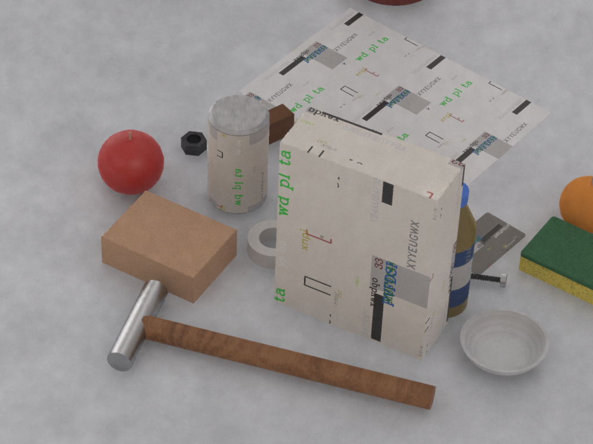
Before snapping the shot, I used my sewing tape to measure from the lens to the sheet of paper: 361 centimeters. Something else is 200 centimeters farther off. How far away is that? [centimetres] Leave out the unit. 561
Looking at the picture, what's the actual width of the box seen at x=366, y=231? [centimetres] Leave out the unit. 26
